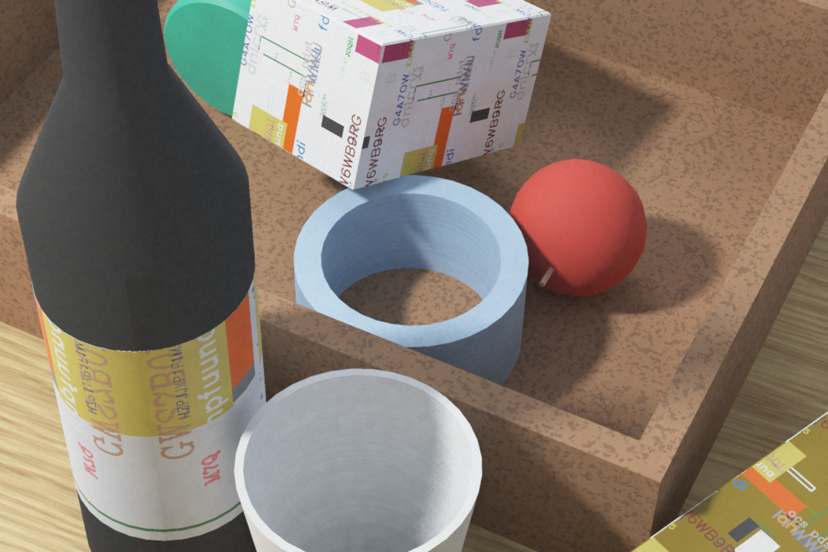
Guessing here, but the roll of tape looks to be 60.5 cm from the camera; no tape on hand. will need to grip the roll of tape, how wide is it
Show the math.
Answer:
Distance ≈ 75.8 cm
Edges: (310, 216), (525, 302)
Apparent span = sqrt((525 - 310)^2 + (302 - 216)^2) = 232 px
Focal length ≈ 1800 px
Real span = distance * apparent span / focal length = 75.8 * 232 / 1800 = 9.8 cm
